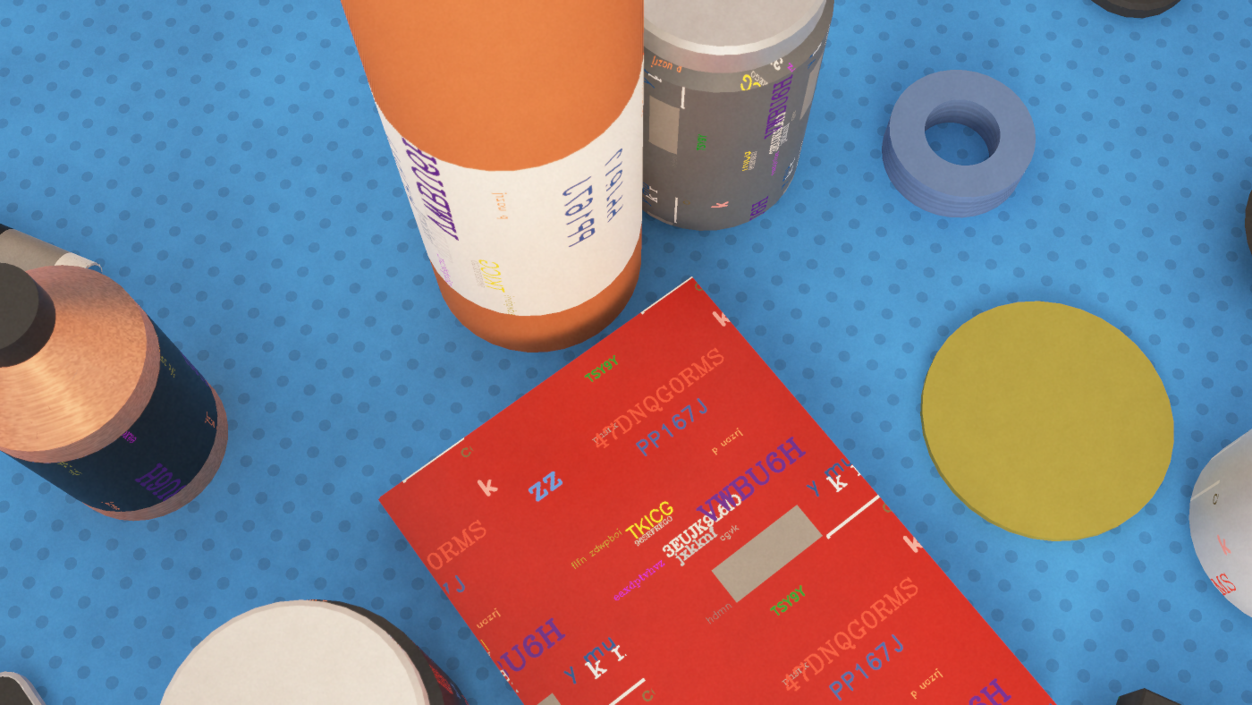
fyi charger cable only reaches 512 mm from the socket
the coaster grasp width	100 mm
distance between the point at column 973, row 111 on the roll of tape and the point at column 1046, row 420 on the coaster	139 mm
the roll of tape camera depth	573 mm
